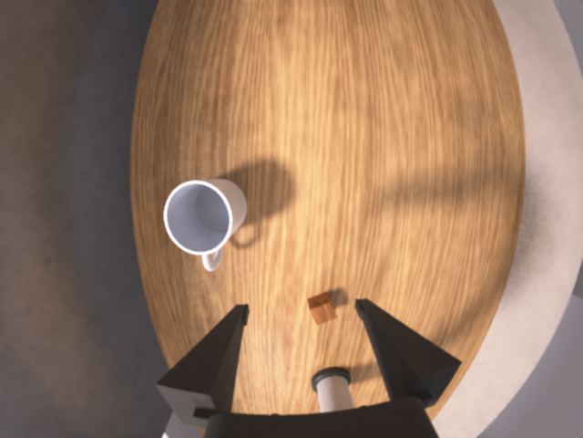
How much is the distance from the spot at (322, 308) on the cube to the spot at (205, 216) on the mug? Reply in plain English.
Straight-line distance, the spot at (322, 308) on the cube to the spot at (205, 216) on the mug: 23.6 cm.
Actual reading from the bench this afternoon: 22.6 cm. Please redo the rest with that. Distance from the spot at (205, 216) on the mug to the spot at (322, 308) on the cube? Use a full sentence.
Measured in 3D, the distance from the spot at (322, 308) on the cube to the spot at (205, 216) on the mug is 22.6 cm.
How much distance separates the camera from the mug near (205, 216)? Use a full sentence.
Relative to the camera, the mug near (205, 216) sits at a depth of 32.6 cm.
